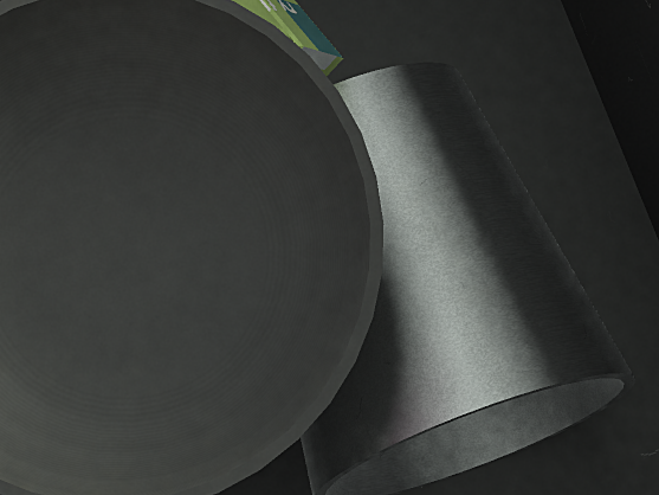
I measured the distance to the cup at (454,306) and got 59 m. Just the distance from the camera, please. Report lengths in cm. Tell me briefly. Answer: That 59 m doesn't fit this picture. I'd estimate 59 cm.
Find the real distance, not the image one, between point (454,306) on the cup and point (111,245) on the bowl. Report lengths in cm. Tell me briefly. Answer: The distance is about 8.3 cm.
